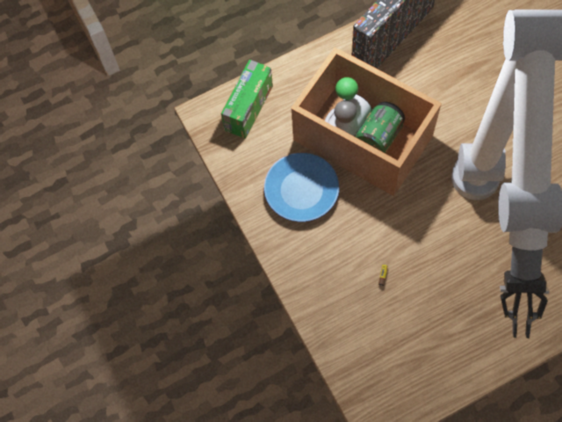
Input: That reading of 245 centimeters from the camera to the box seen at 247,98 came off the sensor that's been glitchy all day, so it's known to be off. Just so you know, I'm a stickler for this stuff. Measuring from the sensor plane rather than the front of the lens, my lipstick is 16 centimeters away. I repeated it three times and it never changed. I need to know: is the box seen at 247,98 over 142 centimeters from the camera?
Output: Yes.
